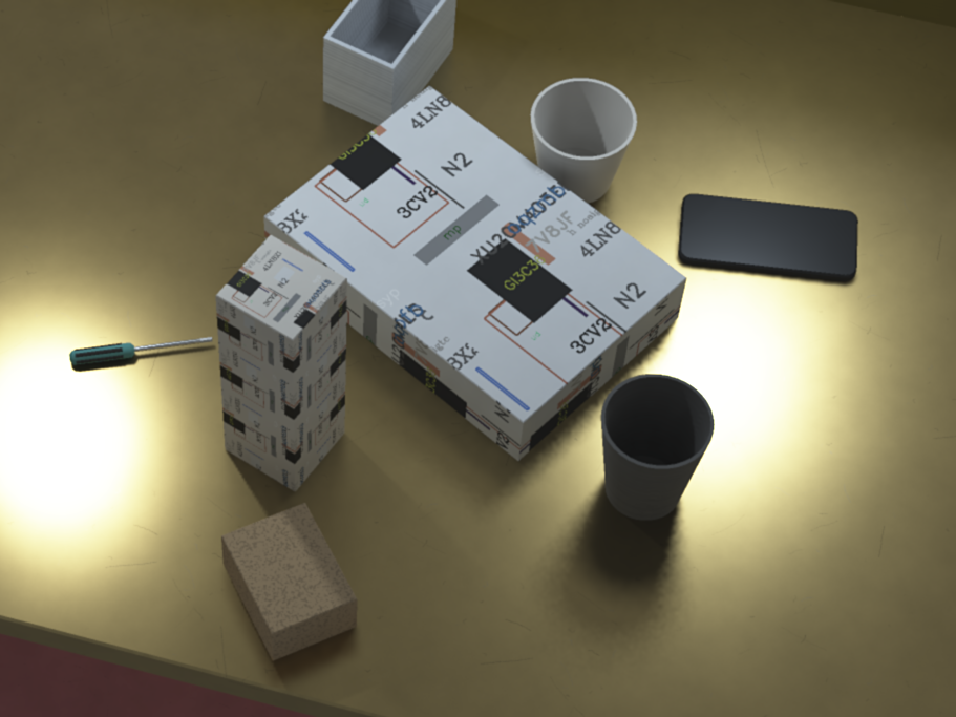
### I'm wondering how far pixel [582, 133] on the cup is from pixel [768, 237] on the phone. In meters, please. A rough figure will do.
Straight line: 0.2 m.

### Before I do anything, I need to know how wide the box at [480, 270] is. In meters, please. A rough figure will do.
Maybe 0.2 m.

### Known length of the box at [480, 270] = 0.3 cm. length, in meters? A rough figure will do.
0.3 cm can't be right. It looks like about 0.3 m.

